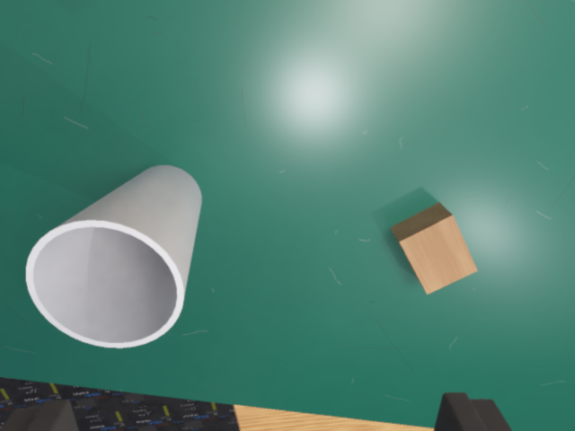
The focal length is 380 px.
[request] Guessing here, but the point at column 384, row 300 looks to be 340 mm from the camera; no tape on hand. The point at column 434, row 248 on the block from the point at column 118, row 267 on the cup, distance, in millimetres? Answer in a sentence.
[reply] The distance is about 214 mm.
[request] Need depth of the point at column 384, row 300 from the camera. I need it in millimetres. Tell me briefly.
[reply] Roughly 325 mm.
